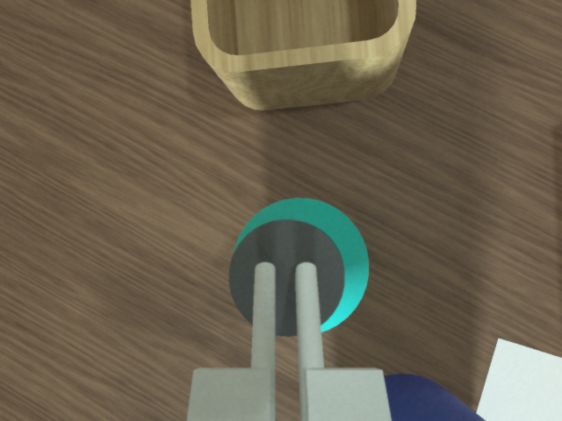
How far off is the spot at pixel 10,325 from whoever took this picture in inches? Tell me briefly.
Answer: I'd say 11 inches.
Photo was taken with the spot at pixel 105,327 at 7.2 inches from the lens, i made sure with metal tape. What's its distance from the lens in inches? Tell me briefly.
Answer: I'll go with the given 7.2 inches.
